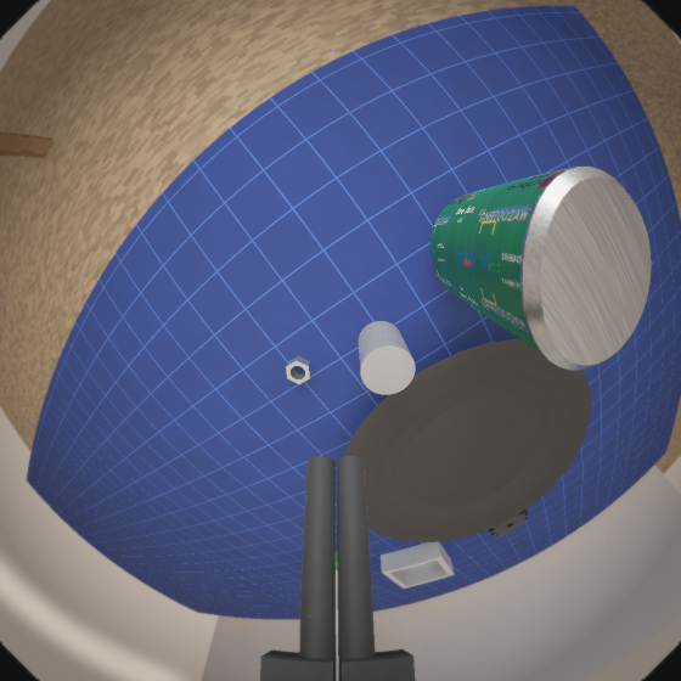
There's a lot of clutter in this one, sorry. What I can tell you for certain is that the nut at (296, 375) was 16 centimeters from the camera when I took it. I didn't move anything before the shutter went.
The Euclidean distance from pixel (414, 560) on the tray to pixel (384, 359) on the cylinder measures 24.3 centimeters.
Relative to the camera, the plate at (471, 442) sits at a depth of 17.5 centimeters.
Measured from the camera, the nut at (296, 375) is 16 centimeters away.
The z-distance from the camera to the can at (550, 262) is 5.1 centimeters.
